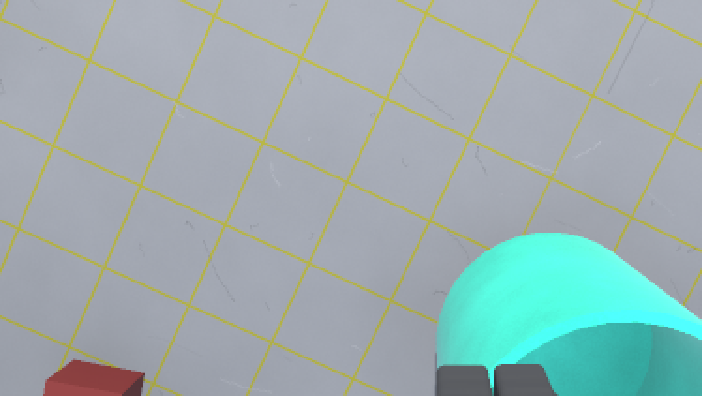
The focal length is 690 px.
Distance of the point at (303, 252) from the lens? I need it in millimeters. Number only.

262

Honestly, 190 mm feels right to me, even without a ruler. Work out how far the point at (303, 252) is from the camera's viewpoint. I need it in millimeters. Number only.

262

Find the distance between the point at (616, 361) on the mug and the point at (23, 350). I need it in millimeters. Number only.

224

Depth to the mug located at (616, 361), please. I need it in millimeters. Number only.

251

